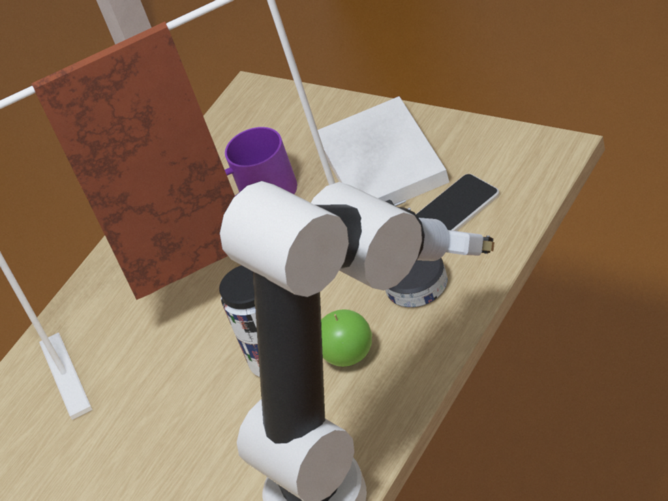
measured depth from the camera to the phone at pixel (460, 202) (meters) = 2.16
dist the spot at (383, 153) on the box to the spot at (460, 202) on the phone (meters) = 0.15
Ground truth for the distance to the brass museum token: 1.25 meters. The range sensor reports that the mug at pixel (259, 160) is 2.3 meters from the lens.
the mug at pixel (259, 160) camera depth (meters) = 2.3
